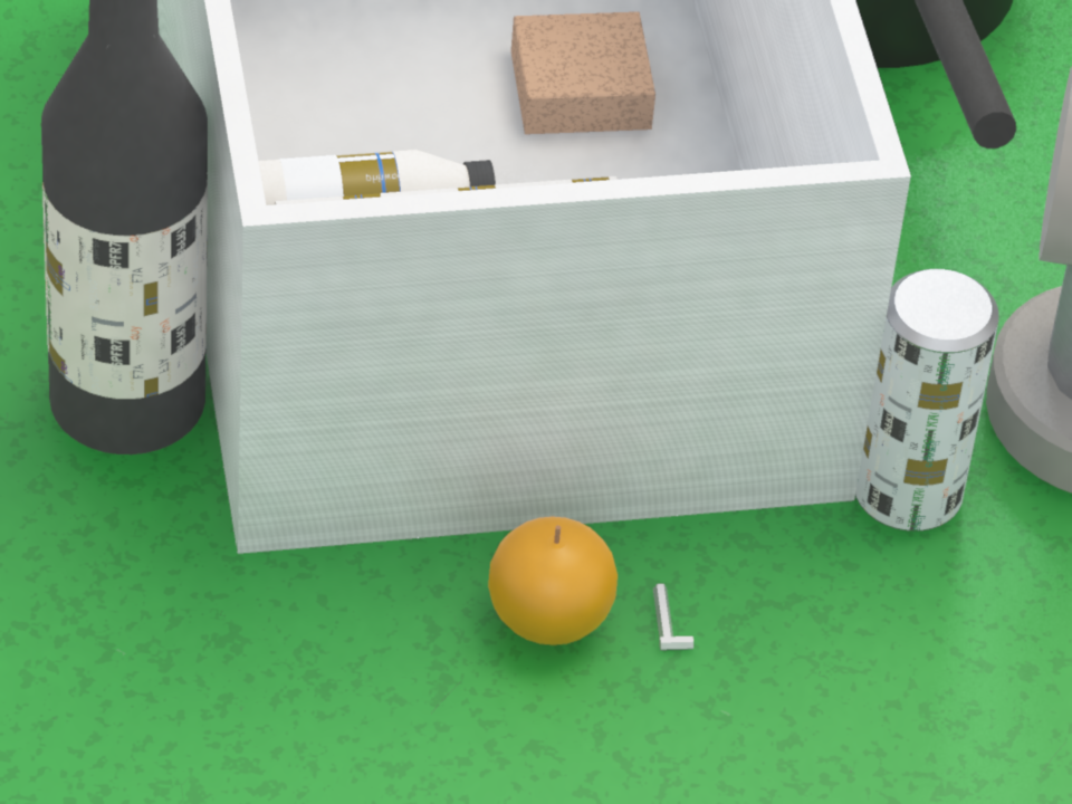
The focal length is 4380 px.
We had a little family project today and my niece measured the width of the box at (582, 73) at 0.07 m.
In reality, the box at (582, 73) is 0.07 m wide.
